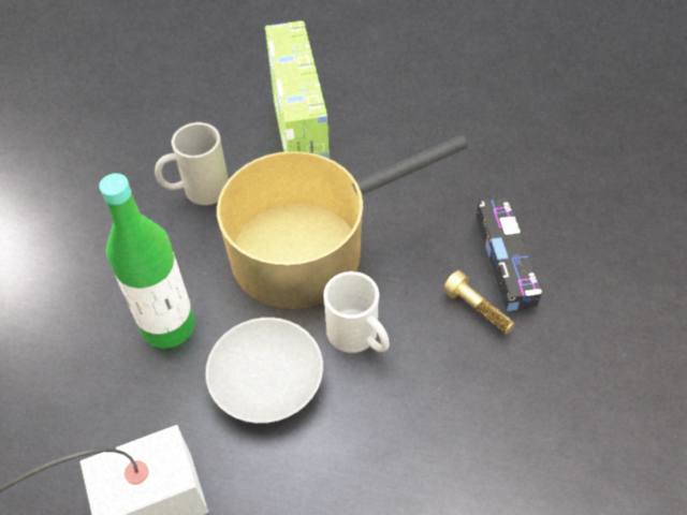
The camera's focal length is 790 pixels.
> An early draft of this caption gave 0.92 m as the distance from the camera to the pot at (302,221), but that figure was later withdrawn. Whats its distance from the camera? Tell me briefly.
I'd say 1.206 m.
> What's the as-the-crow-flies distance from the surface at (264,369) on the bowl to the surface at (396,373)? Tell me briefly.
Around 0.178 m, point to point.
